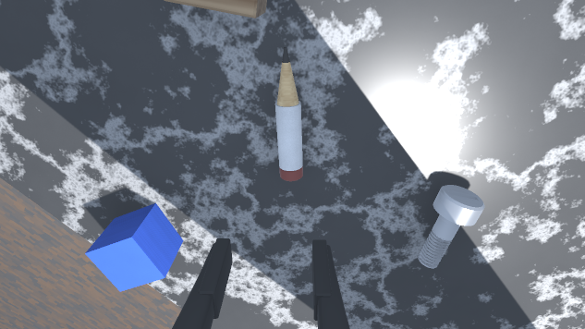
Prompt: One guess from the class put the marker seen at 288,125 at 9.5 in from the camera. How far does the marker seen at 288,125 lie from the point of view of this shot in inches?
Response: 8.6

